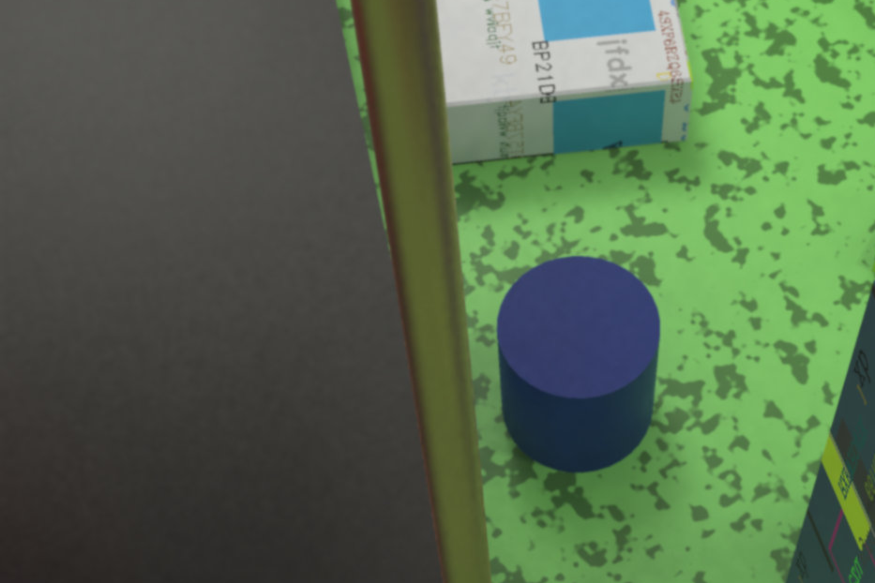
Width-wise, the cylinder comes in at 3.6 cm.
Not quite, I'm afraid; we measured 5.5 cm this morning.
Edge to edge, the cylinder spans 5.5 cm.
